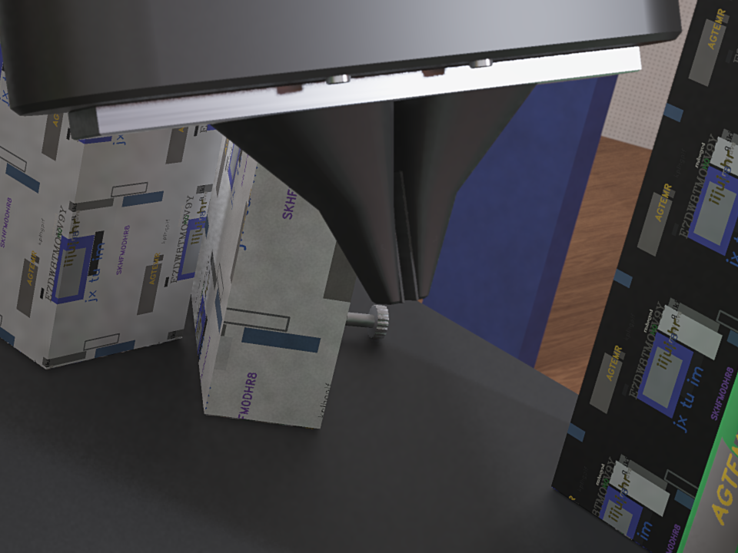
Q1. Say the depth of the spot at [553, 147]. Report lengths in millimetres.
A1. Somewhere near 2124 millimeters.

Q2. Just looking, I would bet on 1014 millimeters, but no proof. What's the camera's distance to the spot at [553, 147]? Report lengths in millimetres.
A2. Depth: 2124 millimeters.

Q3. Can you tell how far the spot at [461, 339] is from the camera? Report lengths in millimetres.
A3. 636 millimeters.

